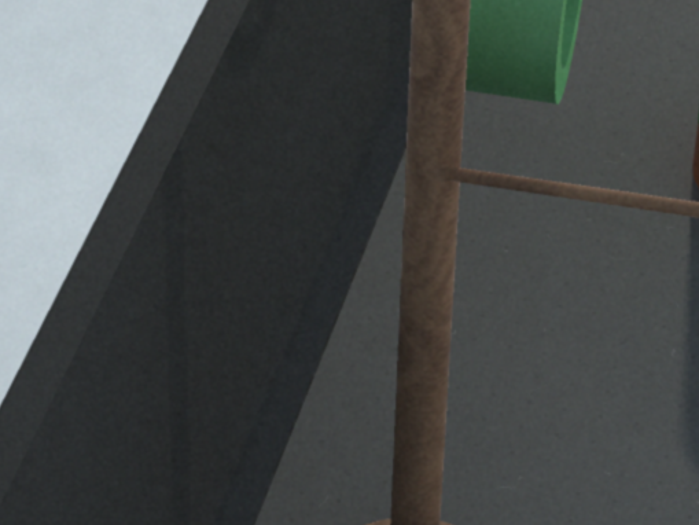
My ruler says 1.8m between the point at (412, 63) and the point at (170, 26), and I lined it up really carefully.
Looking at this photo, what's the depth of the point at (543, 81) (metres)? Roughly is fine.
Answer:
1.2m
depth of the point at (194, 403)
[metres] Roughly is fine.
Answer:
1.3m
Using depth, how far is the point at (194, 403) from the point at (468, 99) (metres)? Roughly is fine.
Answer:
0.4m
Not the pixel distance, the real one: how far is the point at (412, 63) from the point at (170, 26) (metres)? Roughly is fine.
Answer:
1.8m
